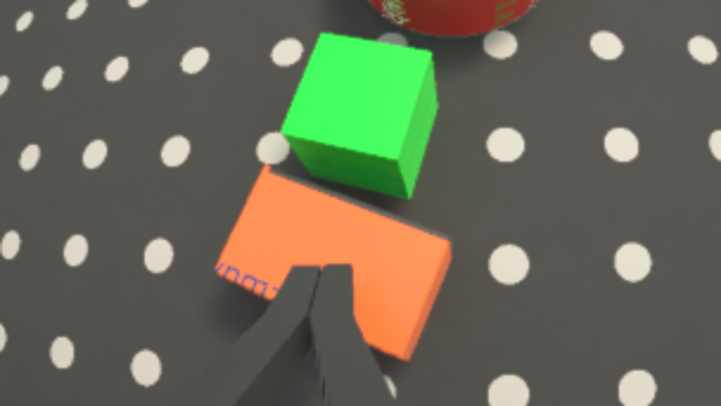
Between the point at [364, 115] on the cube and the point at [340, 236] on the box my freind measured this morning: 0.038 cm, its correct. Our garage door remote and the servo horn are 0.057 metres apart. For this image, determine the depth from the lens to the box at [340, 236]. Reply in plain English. Close to 0.167 metres.
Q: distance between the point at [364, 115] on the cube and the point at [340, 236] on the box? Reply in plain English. Roughly 0.038 metres. The 0.038 cm figure must have the wrong number or unit.
